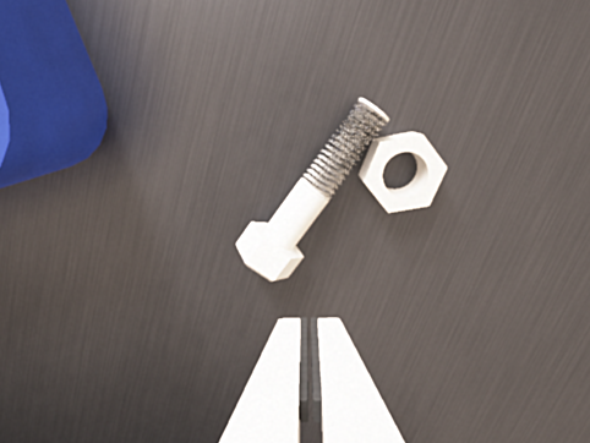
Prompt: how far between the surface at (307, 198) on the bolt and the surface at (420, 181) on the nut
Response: 6.5cm.

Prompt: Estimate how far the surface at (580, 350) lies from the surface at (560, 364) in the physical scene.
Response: 1.6cm.

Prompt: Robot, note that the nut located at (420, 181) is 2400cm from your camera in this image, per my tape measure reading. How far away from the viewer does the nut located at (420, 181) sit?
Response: It looks closer to 22cm, so I'd double-check that 2400cm.

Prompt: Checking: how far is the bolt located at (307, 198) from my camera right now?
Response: 21cm.

